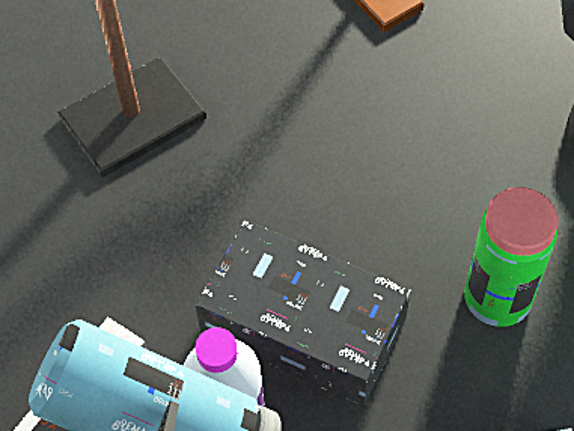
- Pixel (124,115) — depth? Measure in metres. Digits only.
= 1.142
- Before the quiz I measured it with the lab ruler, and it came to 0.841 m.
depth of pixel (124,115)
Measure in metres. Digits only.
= 0.841
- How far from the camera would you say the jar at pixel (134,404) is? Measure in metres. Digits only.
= 0.527
